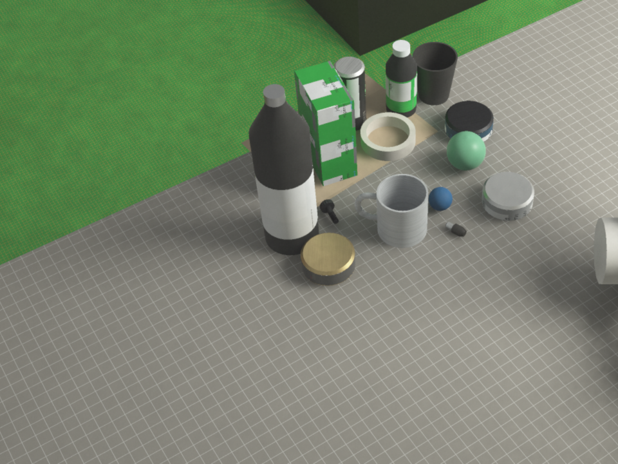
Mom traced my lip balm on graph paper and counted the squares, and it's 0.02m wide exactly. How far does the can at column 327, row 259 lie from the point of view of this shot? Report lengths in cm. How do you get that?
Physical size ≈ 8.4 cm
Edge pixels: (300, 259), (355, 259)
Apparent size = 355 − 300 = 55 px
Focal length ≈ 1020 px
Depth = focal length × physical size / apparent size = 1020 × 8.4 / 55 = 155.8 cm
